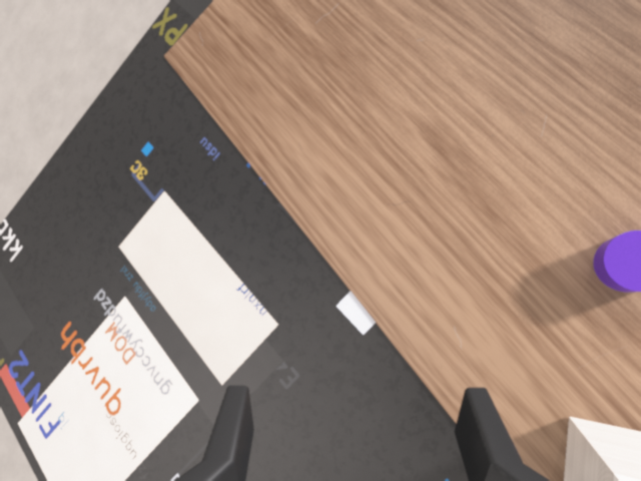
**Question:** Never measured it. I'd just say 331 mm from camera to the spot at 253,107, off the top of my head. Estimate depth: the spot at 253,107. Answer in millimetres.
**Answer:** 344 mm

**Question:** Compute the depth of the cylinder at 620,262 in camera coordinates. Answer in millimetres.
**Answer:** 225 mm

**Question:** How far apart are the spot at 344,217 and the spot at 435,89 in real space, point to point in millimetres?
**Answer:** 109 mm

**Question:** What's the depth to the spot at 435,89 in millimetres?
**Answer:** 294 mm

